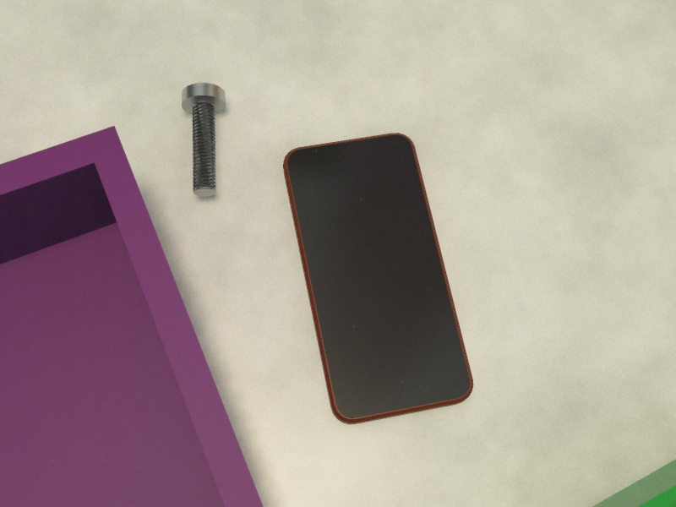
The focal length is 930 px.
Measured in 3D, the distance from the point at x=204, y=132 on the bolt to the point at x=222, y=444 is 7 inches.
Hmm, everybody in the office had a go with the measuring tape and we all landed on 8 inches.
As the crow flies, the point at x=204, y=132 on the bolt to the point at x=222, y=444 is 8 inches.
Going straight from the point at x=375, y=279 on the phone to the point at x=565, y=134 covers 6 inches.
